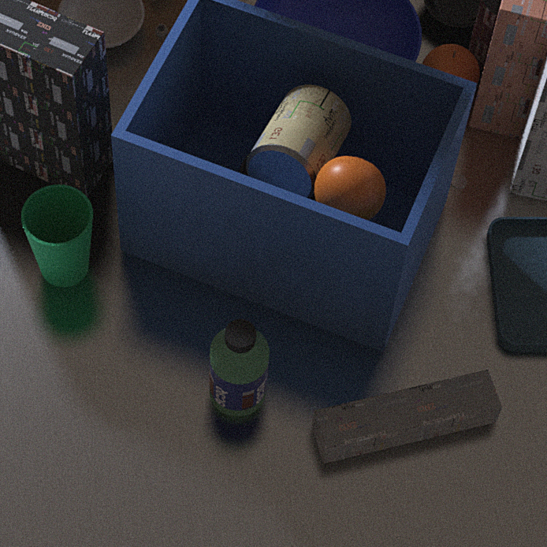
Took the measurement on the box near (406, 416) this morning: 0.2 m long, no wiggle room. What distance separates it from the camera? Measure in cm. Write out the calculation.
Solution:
Real size ~ 20.0 cm (given)
Edges: (315, 437), (497, 394)
Size in pixels = sqrt((497 - 315)**2 + (437 - 394)**2) = 187 px
Focal length ~ 1550 px
Depth = focal length * real size / size in pixels = 1550 * 20.0 / 187 = 165.8 cm
